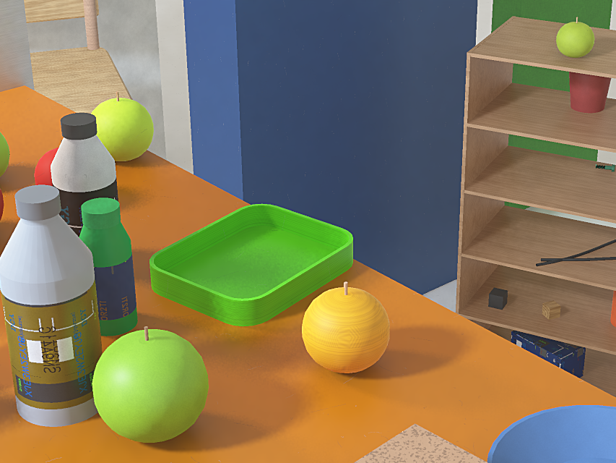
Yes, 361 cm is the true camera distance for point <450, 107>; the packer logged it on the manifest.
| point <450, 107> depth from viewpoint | 361 cm |
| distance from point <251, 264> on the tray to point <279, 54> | 168 cm |
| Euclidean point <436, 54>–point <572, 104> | 47 cm |
